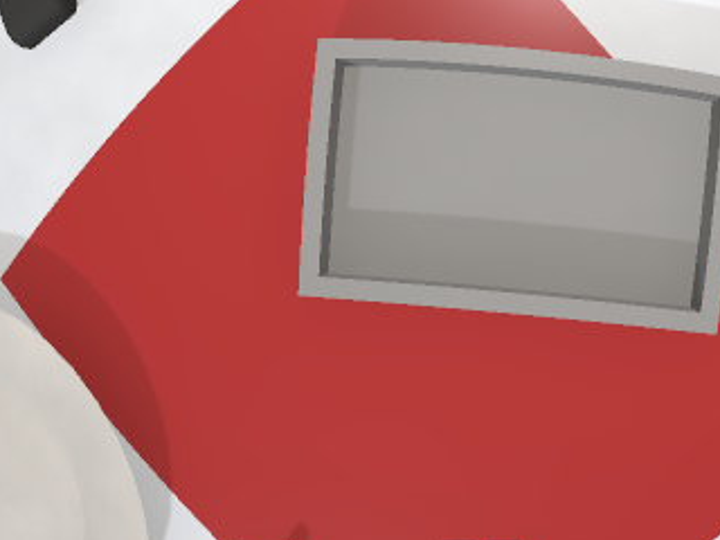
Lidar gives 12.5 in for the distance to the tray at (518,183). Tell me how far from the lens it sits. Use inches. 12.5 in
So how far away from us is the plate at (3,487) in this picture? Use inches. Roughly 15.6 in
